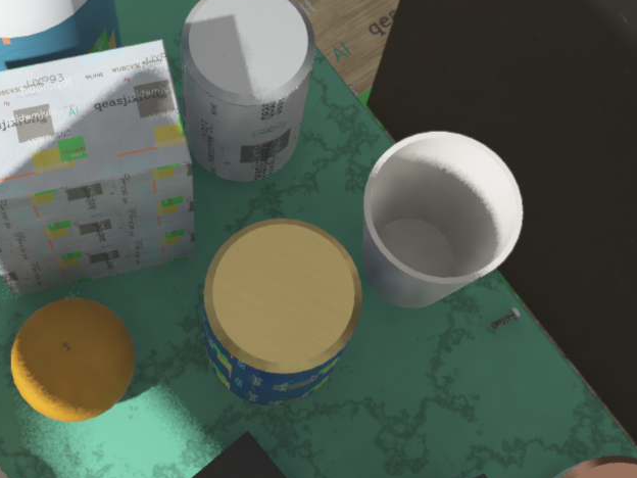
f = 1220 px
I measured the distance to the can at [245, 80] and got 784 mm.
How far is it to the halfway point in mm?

392 mm.

